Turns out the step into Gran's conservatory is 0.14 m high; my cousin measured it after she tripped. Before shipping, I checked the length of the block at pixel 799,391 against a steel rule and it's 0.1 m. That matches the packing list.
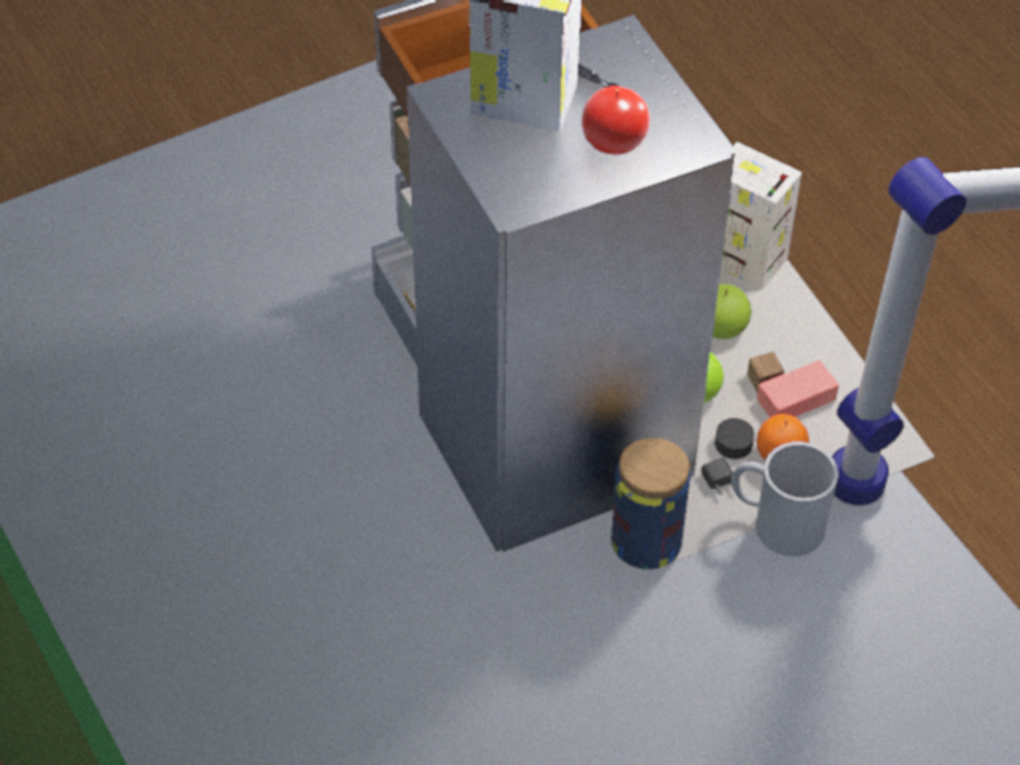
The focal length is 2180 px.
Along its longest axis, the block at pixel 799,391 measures 0.1 m.
